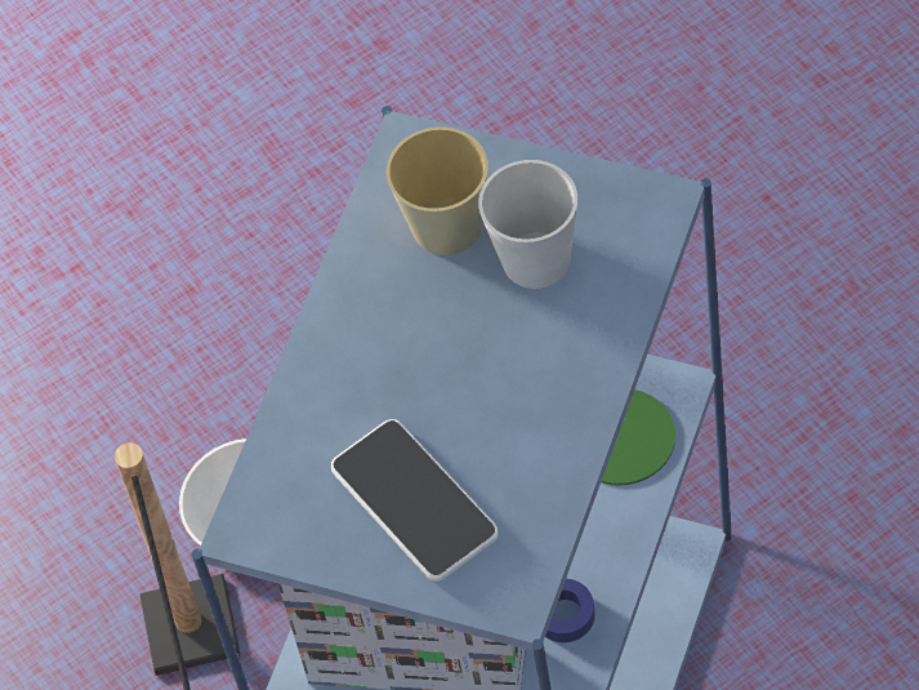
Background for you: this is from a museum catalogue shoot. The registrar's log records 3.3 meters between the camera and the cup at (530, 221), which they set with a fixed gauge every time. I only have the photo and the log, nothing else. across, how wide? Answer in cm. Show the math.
Distance from the camera = 330.0 cm (your figure)
Endpoints: (491, 240), (577, 204)
Apparent span = √((577 - 491)² + (240 - 204)²) = 93 px
Focal length ≈ 3330 px
True span = distance from the camera · apparent span / focal length = 330.0 · 93 / 3330 = 9.2 cm
